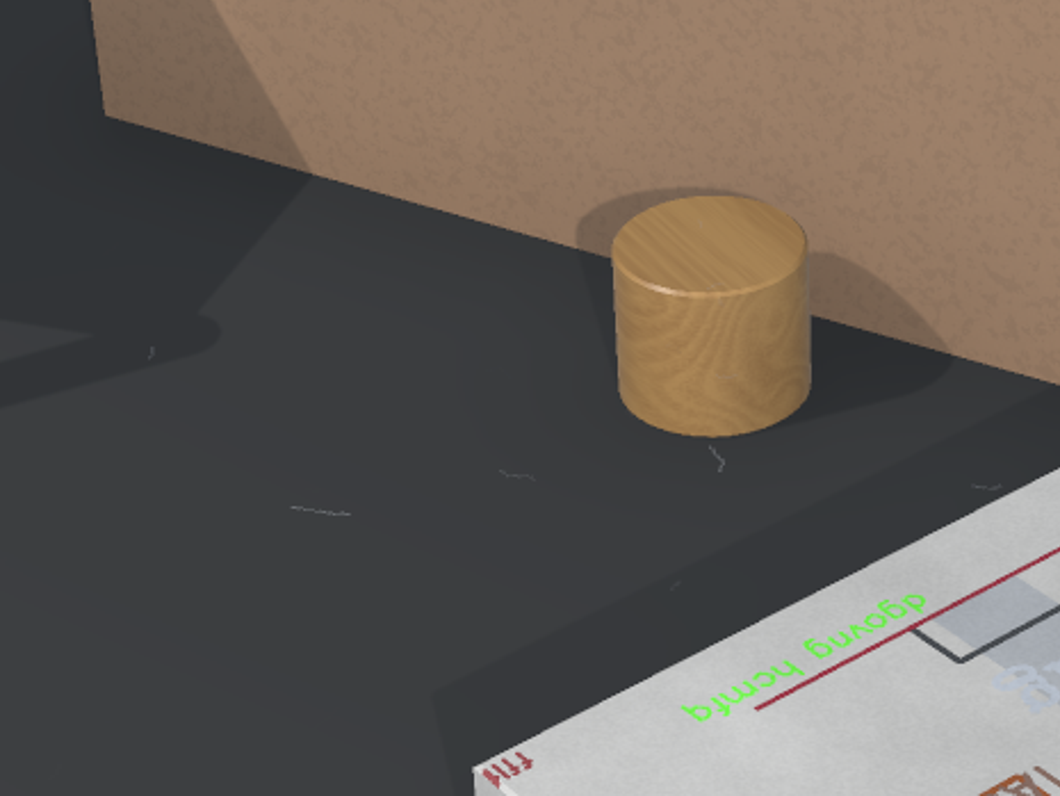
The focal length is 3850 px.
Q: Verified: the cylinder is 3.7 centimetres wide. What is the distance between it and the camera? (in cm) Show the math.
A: True size ≈ 3.7 cm (from the question)
Edge pixels: (615, 319), (807, 314)
Size in pixels = √((807 − 615)² + (319 − 314)²) = 192 px
Distance = focal length × true size / size in pixels = 3850 × 3.7 / 192 = 74.2 cm
